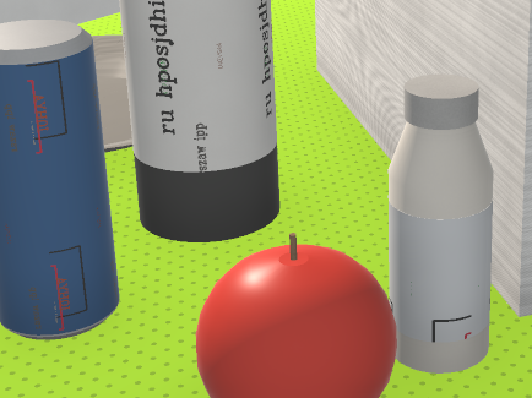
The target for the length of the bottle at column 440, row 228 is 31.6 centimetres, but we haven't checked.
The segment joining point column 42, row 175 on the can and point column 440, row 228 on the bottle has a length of 16.7 centimetres.
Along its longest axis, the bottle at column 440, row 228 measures 12.5 centimetres.
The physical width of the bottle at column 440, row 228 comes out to 4.2 centimetres.
